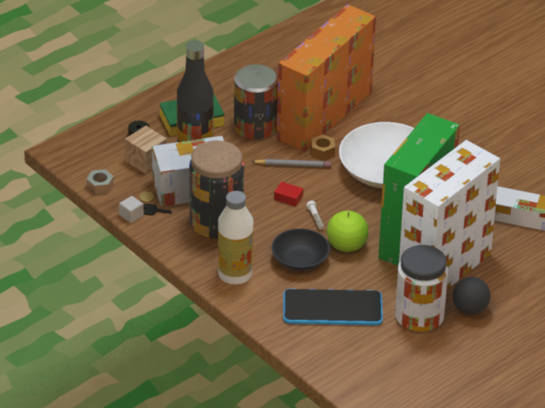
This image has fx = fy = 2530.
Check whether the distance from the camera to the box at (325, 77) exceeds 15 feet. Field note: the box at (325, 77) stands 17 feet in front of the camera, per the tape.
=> Yep
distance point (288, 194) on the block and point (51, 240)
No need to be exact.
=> 4 feet
